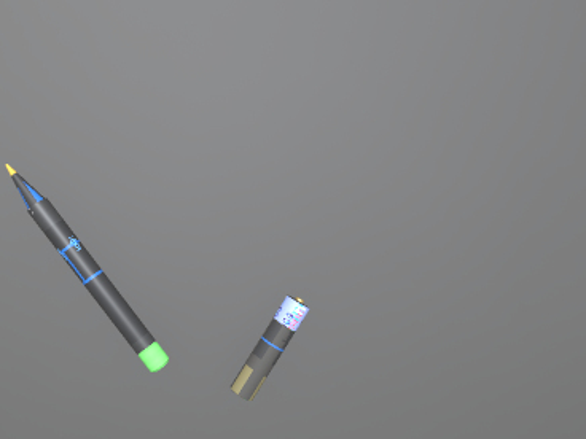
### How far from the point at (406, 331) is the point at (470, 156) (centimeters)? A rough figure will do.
8

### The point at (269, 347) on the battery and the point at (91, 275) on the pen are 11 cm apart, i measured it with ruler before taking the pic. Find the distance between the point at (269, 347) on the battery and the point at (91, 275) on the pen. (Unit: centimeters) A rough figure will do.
11

